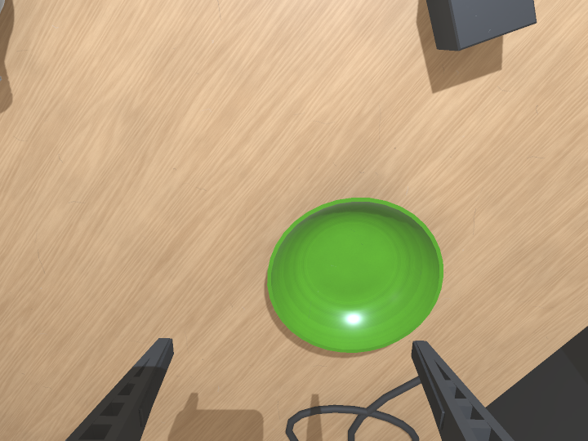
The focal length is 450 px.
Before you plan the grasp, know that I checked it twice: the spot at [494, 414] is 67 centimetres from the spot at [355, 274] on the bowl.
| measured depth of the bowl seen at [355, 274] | 42 centimetres |
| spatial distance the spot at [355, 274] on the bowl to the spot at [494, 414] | 67 centimetres |
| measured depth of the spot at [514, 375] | 47 centimetres |
